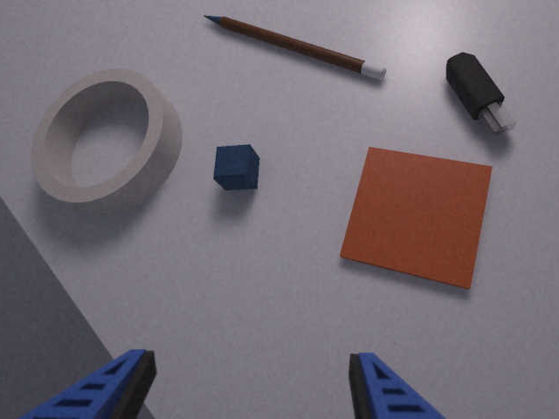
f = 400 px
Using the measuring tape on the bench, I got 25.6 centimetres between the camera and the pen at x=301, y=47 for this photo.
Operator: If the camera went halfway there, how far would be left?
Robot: 12.8 centimetres
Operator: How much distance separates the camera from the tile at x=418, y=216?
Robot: 20.4 centimetres
